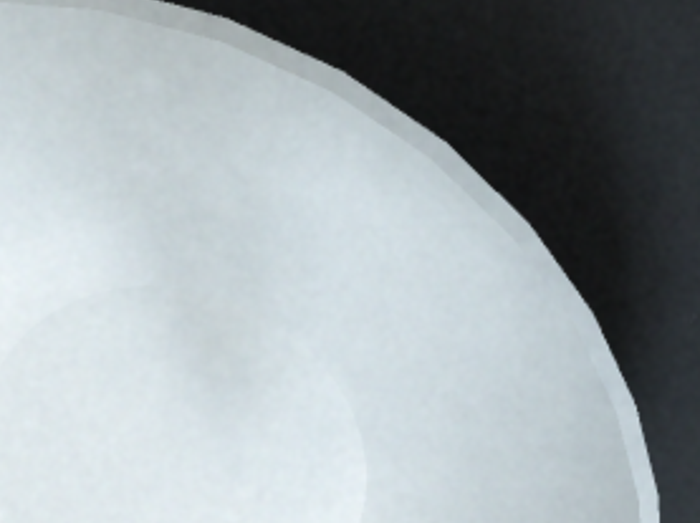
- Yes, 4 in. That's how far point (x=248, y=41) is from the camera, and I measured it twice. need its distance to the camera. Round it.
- 4 in
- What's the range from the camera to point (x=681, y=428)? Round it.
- around 6 in
